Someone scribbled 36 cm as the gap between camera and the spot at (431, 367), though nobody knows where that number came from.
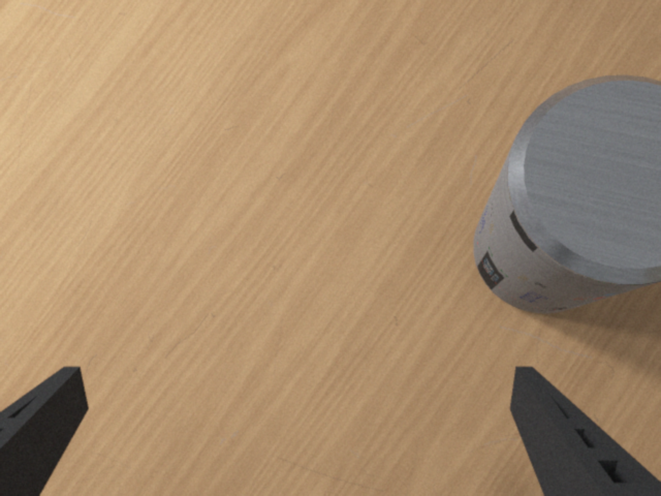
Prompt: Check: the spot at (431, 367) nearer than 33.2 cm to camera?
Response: yep

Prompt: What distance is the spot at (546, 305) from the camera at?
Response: Roughly 23 cm.

